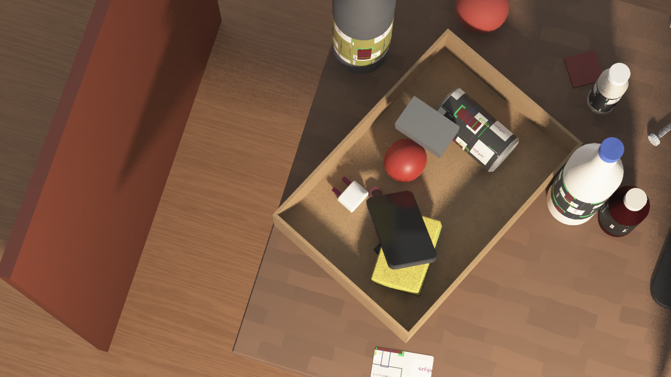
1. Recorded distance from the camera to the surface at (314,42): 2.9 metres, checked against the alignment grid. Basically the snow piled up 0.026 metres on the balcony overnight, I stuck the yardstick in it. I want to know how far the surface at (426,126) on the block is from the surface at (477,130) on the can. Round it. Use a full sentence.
The segment joining the surface at (426,126) on the block and the surface at (477,130) on the can has a length of 0.1 metres.
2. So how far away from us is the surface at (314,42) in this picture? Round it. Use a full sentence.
The distance from the camera to the surface at (314,42) is 2.9 metres.
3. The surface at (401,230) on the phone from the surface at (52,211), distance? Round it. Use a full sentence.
As the crow flies, the surface at (401,230) on the phone to the surface at (52,211) is 0.5 metres.
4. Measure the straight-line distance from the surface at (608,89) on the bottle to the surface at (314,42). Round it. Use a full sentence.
A string stretched from the surface at (608,89) on the bottle to the surface at (314,42) would measure 1 metre.
